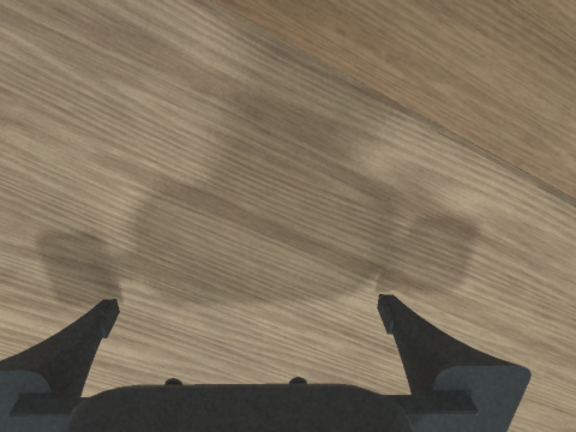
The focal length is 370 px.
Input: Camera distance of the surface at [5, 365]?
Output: Estimated at 105 millimetres.
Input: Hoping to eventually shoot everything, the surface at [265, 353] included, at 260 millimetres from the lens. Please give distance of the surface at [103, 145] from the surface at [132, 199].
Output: That's roughly 22 millimetres.
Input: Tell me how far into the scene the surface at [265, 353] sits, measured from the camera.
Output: I'd say 179 millimetres.
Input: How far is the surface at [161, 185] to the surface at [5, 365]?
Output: Roughly 74 millimetres in a straight line.
